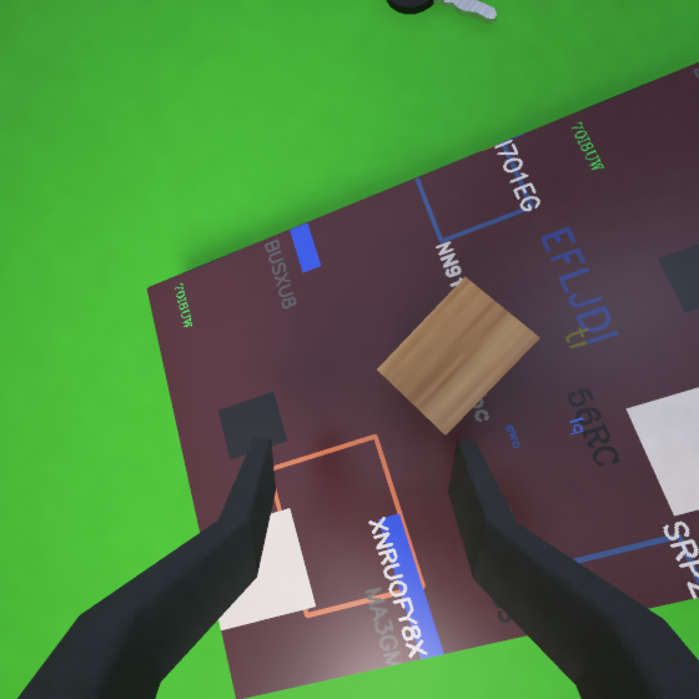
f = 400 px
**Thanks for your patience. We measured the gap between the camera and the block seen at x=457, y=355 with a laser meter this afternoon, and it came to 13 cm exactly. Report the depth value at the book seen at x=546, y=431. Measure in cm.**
It's 15.5 cm away.

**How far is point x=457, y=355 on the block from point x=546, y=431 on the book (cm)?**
5.6 cm

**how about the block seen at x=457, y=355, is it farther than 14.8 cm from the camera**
no

